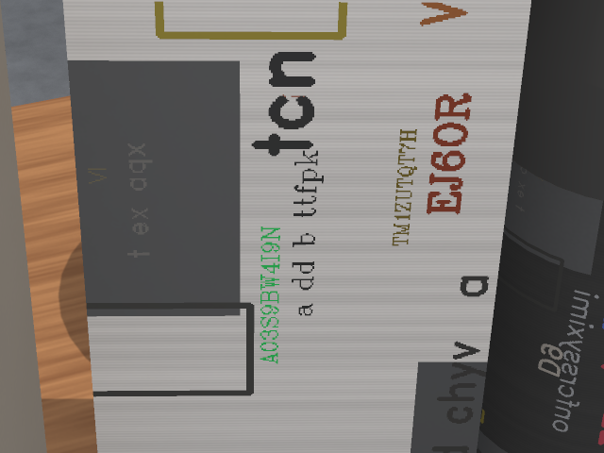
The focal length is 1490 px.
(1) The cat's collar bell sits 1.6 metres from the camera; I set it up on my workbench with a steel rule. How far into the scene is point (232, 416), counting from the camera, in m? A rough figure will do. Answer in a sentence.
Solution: Seen from the camera, point (232, 416) lies at a depth of 0.28 metres.
